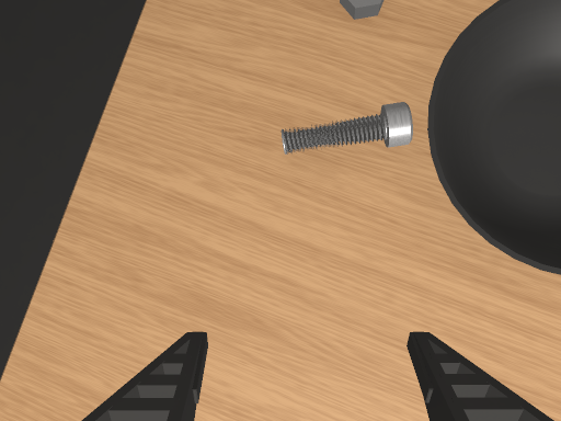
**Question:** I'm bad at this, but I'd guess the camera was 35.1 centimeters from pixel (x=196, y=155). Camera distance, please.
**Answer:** Roughly 27.5 centimeters.

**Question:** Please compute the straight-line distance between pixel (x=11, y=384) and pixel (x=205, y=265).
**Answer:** Looks like 14.9 centimeters.

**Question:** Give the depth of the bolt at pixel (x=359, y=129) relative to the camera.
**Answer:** Roughly 24.7 centimeters.

